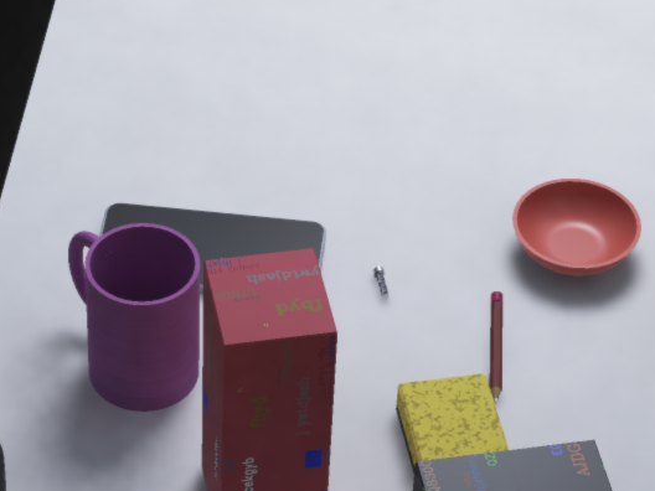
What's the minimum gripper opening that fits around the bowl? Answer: Width-wise, the bowl comes in at 0.09 meters.
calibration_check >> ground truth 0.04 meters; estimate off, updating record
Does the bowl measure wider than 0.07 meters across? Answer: No.
